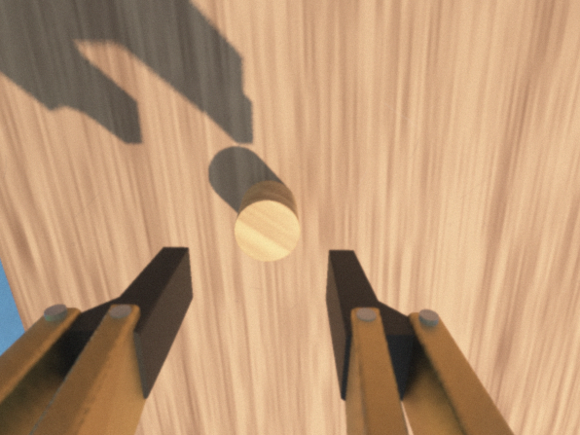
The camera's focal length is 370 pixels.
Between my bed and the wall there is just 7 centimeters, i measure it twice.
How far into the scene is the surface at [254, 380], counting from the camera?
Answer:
25.1 centimeters
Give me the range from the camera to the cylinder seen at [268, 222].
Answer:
17.2 centimeters
